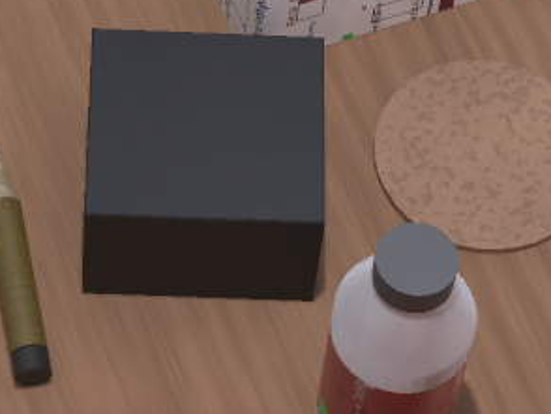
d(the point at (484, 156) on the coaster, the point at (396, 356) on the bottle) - 180 millimeters.
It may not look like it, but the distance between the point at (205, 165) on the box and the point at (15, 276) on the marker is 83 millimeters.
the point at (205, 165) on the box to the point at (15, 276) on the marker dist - 83 millimeters.
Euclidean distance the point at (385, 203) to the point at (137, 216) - 118 millimeters.
